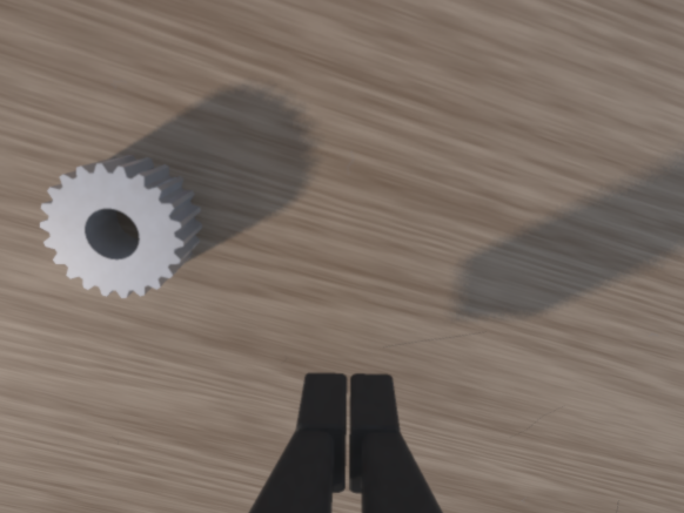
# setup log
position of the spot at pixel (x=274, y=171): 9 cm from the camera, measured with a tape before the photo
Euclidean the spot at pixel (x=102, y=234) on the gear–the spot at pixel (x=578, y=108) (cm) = 10
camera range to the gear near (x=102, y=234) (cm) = 9
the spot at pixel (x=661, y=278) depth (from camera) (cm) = 10
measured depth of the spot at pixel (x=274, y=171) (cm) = 9
